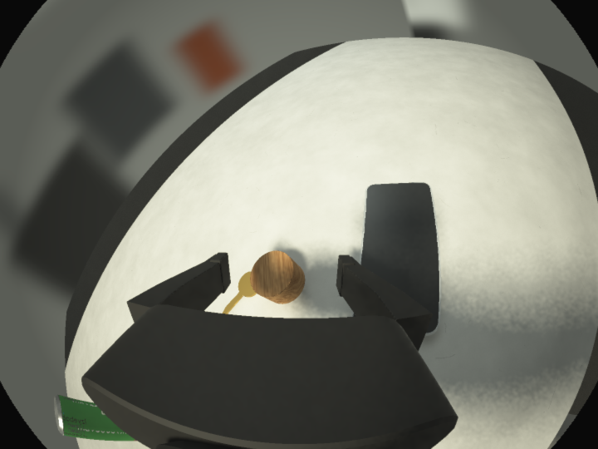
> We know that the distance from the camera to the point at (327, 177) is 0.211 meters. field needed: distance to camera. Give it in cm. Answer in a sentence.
It's 21.1 cm.
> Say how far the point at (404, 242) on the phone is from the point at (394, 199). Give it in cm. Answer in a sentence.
It comes to 4 cm.
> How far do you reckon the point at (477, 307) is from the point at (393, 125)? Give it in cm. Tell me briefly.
21.2 cm
